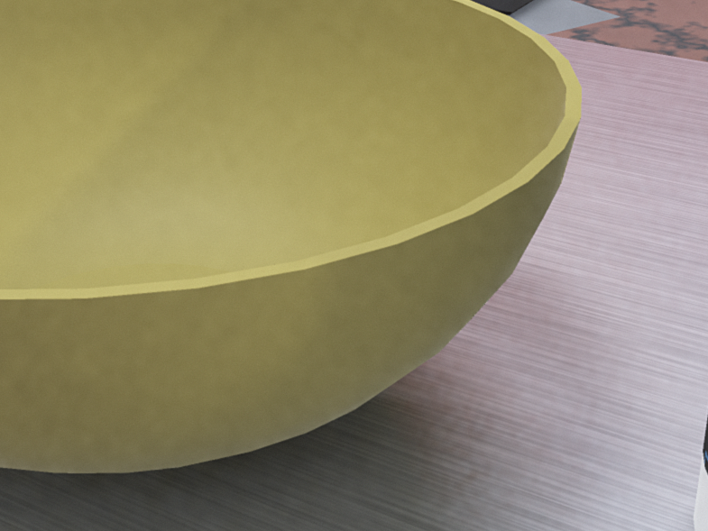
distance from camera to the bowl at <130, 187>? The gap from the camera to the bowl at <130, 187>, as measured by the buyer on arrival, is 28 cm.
It's 28 cm.
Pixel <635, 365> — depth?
That's 23.9 cm.
